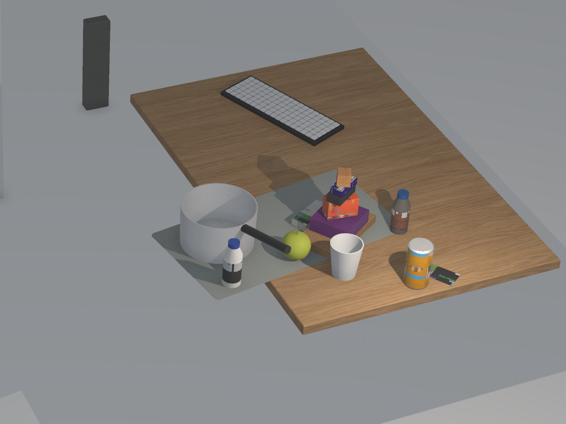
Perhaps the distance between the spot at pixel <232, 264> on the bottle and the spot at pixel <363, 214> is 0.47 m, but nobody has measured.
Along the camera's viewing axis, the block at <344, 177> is 5.27 m out.
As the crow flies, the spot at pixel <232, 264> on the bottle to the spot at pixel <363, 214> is 0.43 m.
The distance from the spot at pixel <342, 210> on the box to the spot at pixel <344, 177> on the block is 0.1 m.
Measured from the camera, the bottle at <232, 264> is 5.14 m away.
